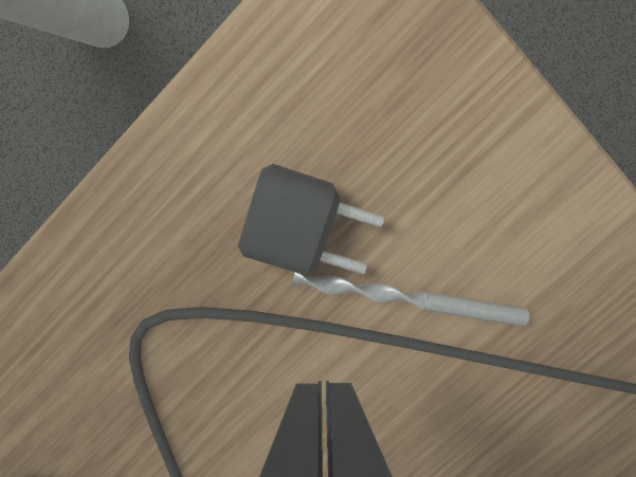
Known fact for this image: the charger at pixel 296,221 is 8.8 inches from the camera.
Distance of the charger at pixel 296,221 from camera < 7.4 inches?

No

